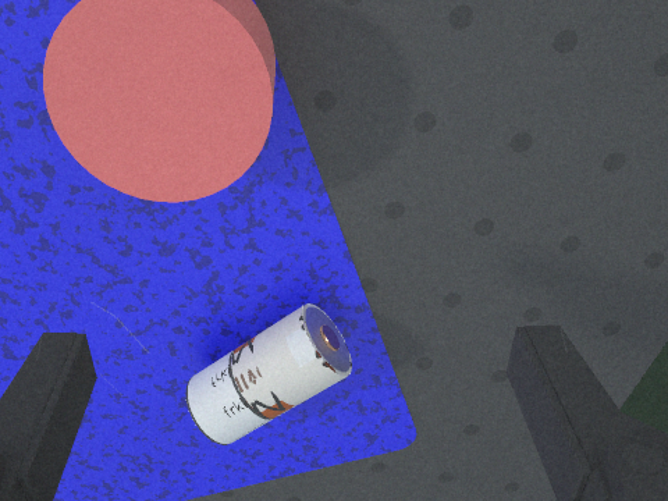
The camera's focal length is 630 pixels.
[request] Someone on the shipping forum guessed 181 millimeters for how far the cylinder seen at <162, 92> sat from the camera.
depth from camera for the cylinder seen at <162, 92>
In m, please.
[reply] 0.139
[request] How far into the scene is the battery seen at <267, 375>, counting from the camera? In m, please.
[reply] 0.193
